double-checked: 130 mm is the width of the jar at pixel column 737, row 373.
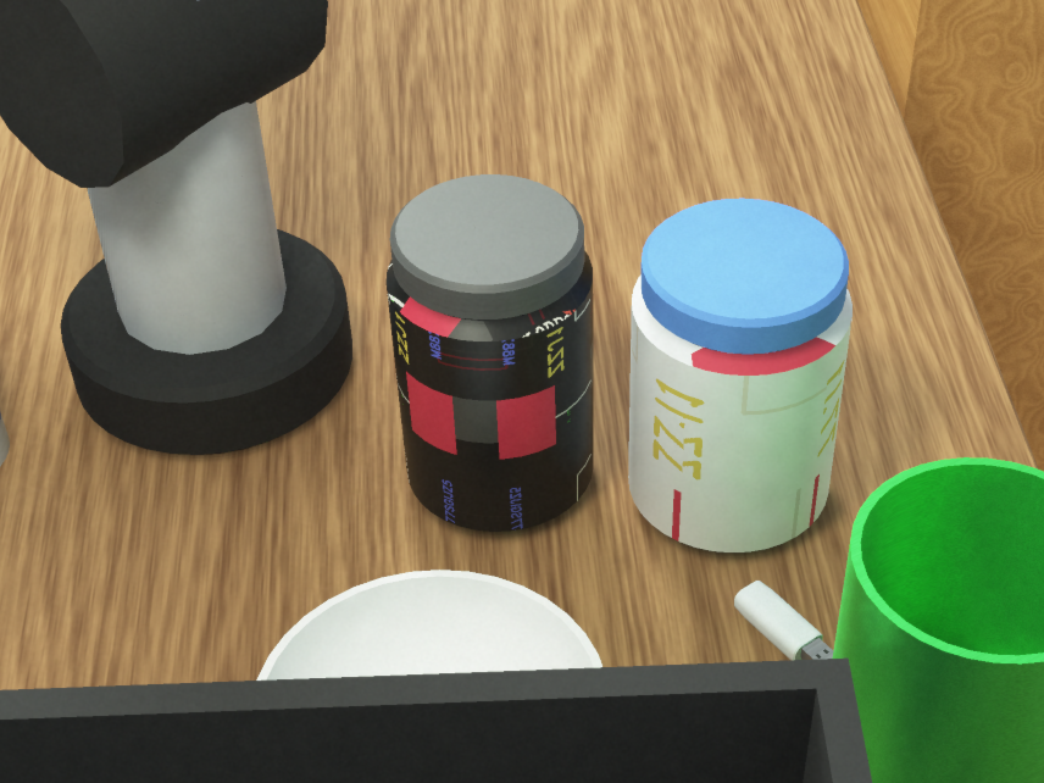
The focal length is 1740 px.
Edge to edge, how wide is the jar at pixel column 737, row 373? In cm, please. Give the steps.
True size = 13.0 cm (your figure)
Answer: 13.0 cm
